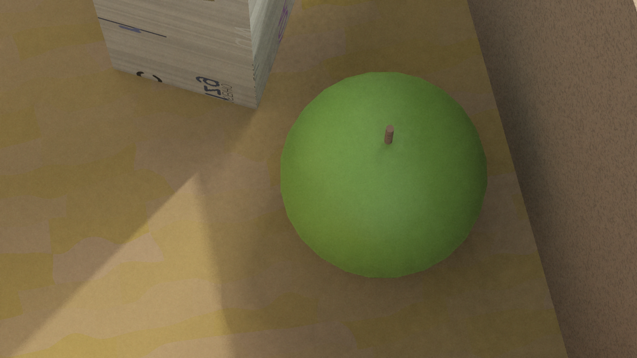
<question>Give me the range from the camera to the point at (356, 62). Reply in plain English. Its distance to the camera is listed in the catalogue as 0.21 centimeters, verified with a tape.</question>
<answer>That 0.21 centimeters doesn't fit this picture. I'd estimate 52.5 centimeters.</answer>
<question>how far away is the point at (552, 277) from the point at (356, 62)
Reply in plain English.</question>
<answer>I get 10.6 centimeters.</answer>
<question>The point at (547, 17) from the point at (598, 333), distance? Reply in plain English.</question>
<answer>Around 9.7 centimeters.</answer>
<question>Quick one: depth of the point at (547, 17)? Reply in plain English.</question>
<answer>It's roughly 42.6 centimeters from the lens.</answer>
